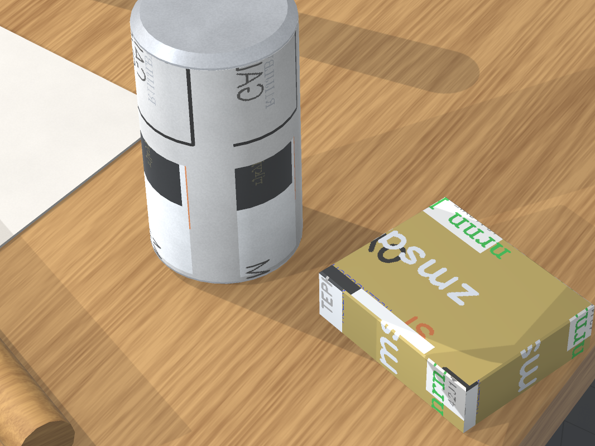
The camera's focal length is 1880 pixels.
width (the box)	9 cm
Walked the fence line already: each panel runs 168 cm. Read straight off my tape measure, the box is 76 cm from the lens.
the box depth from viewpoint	76 cm
